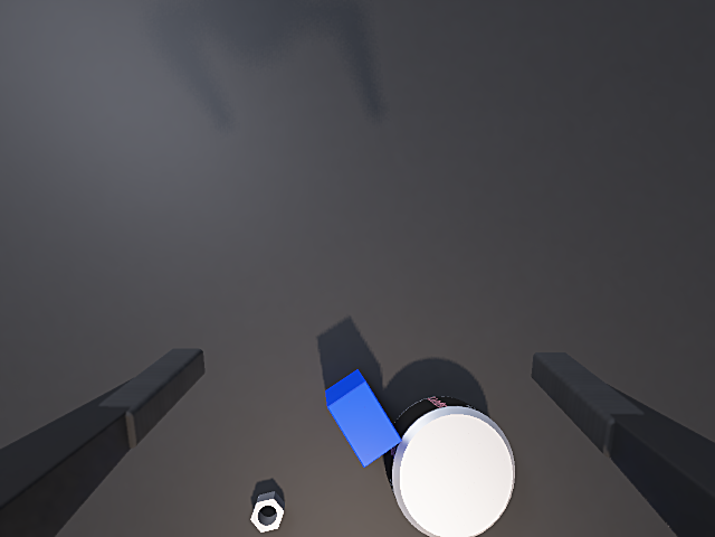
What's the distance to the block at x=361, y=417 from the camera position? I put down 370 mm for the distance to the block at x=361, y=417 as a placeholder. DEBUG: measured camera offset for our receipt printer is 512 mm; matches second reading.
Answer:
221 mm
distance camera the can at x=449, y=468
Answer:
233 mm
